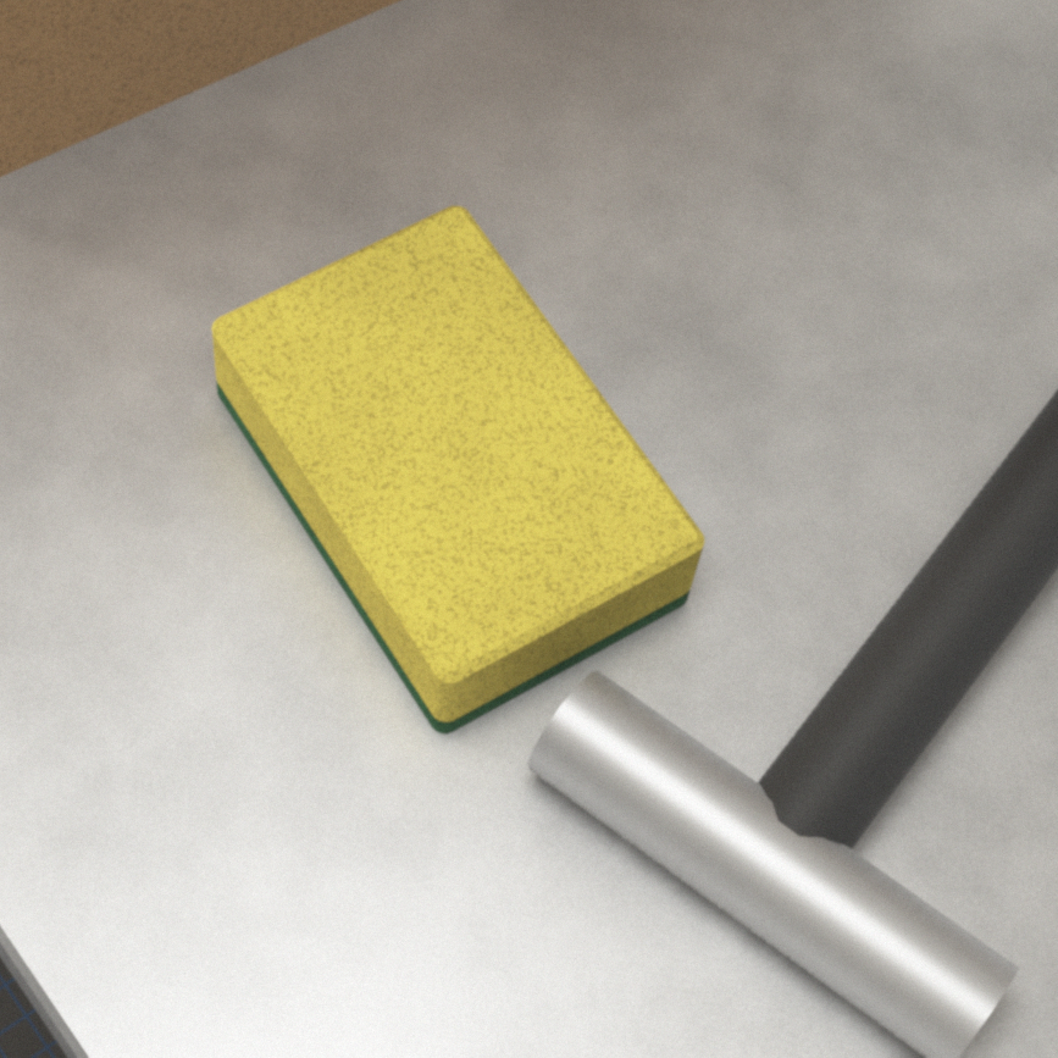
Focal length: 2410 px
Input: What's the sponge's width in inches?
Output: 2.9 inches, roughly.
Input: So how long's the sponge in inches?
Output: It's 4.4 inches long.
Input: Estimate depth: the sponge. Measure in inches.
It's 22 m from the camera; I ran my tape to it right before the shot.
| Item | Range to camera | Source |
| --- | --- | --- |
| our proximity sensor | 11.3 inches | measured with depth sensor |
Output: I think there's been a mix-up: it looks like 21.5 inches, not 22 m.
